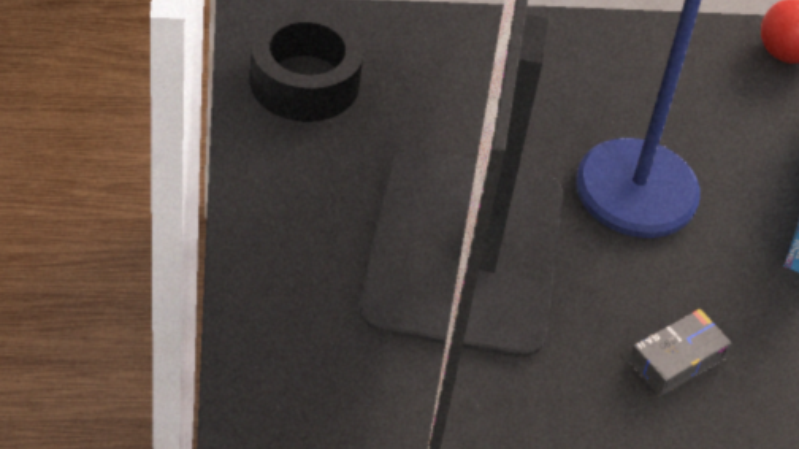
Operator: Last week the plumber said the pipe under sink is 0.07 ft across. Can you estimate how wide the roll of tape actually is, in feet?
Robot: 0.4 ft
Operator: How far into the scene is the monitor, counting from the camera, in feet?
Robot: 5 ft
